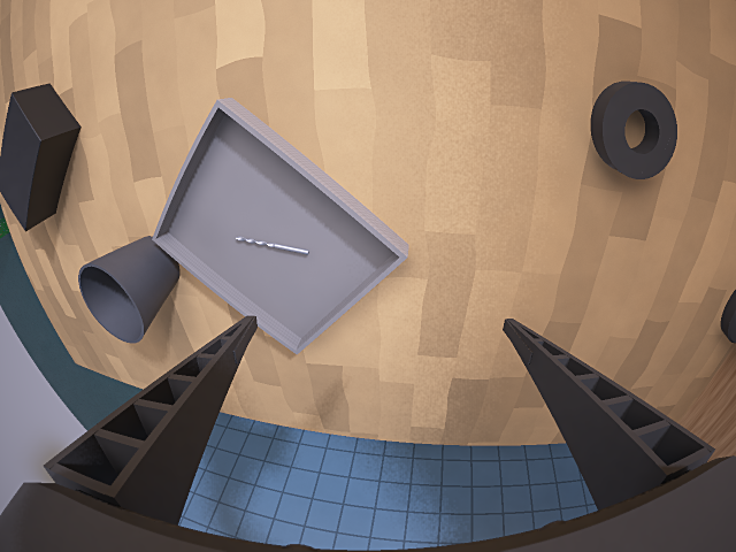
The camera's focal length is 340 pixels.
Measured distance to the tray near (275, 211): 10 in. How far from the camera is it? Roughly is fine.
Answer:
10 in
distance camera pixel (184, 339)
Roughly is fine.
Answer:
about 14 in
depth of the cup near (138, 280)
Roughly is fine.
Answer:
about 10 in
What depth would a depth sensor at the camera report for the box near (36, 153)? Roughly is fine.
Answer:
about 8 in
